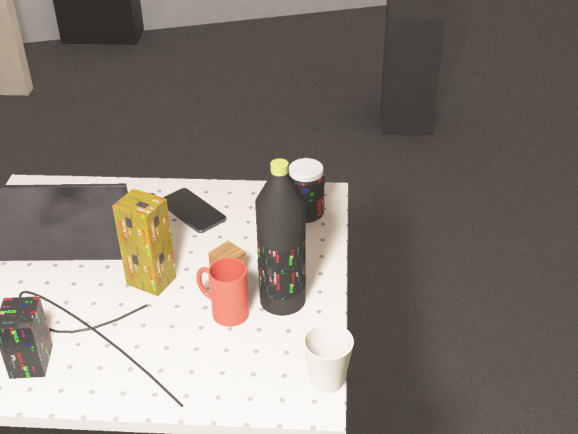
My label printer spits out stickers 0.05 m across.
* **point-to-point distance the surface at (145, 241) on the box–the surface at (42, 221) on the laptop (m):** 0.23
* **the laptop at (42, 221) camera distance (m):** 1.55
